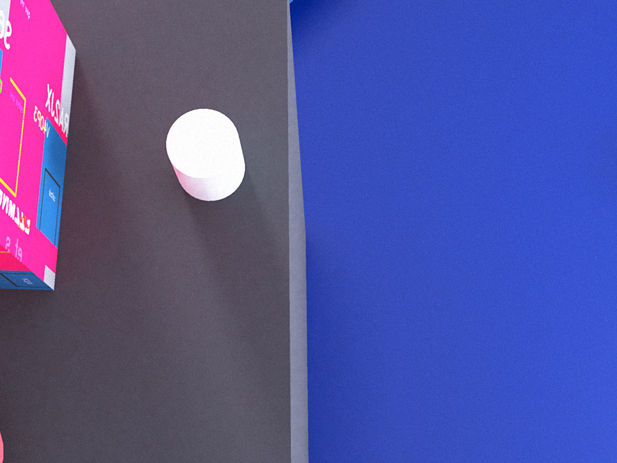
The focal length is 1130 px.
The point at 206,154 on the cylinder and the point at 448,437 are 17.2 inches apart.
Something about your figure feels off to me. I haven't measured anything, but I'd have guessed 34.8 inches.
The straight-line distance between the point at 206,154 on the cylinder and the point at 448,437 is 17.2 inches.
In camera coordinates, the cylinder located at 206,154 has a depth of 14.5 inches.
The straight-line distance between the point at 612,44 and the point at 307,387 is 13.1 inches.
